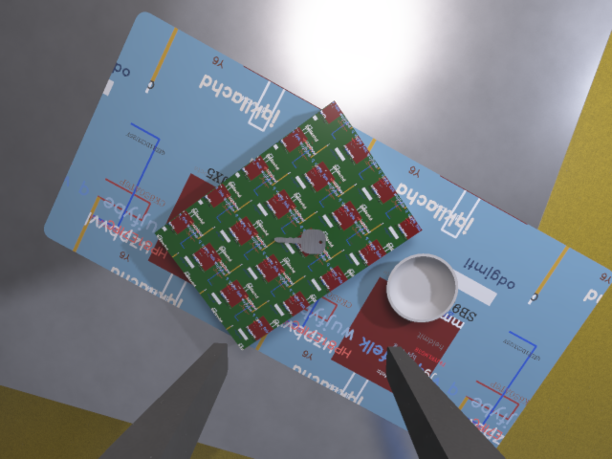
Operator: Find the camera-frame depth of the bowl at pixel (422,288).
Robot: 373 mm.
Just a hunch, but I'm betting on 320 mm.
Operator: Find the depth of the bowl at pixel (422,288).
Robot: 373 mm.
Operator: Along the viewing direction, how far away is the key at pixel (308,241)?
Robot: 348 mm.
